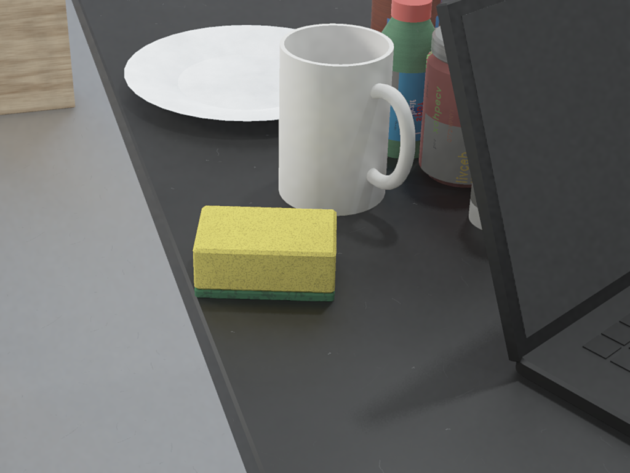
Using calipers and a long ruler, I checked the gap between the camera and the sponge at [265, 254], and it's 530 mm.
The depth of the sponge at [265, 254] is 530 mm.
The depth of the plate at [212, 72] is 767 mm.
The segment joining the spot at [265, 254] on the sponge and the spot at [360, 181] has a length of 97 mm.
